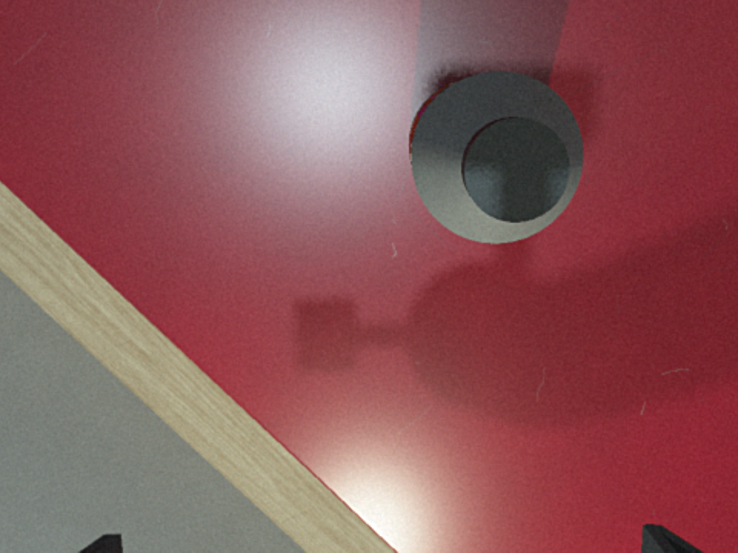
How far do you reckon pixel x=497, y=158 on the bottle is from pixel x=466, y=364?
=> Approx. 20.4 cm
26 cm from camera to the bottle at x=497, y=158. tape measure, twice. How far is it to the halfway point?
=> 13 cm
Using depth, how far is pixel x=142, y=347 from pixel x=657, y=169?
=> Approx. 86.5 cm
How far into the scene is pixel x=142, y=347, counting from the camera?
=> Approx. 115.6 cm
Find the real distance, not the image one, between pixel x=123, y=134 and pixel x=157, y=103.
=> Approx. 2.4 cm
